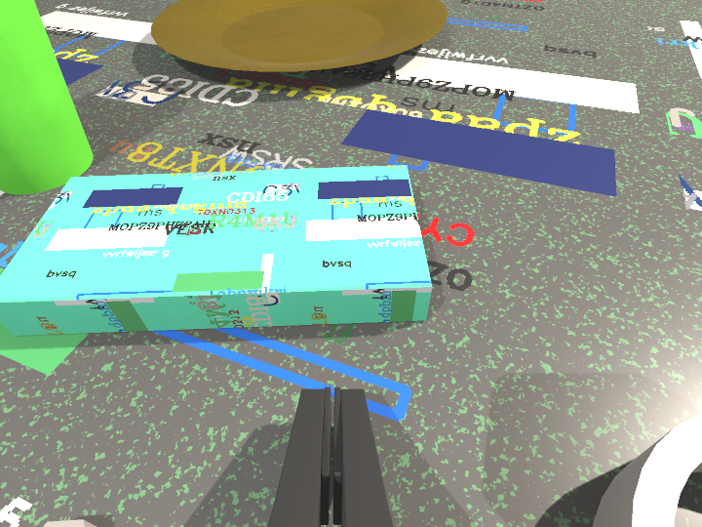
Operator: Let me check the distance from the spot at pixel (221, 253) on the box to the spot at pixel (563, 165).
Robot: 182 millimeters
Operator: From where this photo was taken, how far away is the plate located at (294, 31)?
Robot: 367 millimeters
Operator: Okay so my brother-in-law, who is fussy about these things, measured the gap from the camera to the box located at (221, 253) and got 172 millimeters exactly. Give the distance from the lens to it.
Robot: 172 millimeters
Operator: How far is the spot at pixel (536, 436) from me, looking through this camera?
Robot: 142 millimeters
